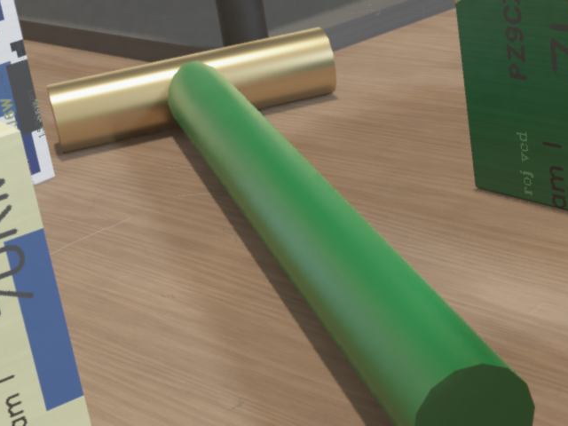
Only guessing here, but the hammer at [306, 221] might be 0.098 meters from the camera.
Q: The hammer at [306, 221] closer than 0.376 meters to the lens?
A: Yes.
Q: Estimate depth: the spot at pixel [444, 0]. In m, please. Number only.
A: 0.615
